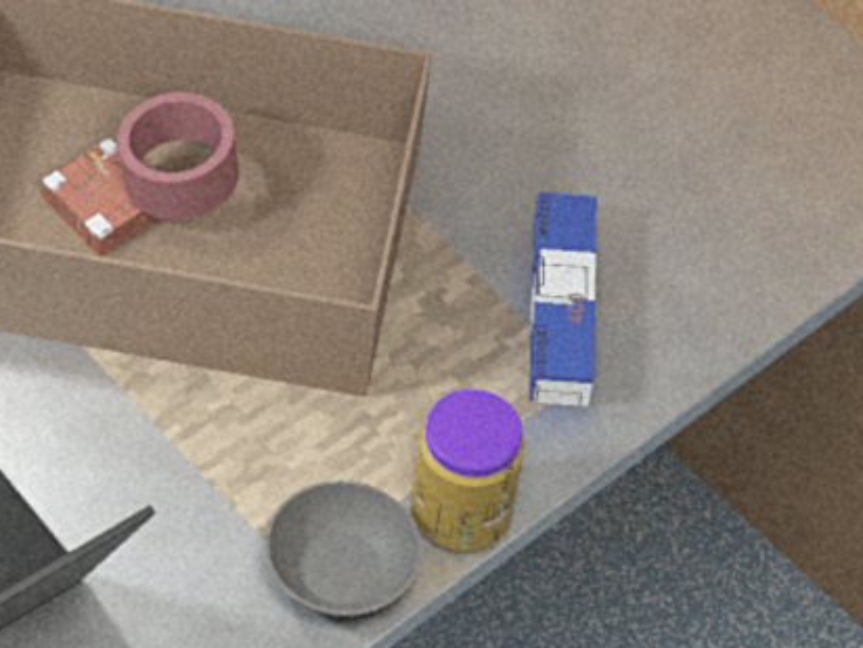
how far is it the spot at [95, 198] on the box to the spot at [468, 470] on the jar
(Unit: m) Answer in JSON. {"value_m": 0.43}
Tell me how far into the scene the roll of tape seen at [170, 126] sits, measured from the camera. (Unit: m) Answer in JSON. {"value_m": 3.69}
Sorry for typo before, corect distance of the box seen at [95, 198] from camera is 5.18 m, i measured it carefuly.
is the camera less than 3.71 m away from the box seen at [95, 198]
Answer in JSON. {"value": false}
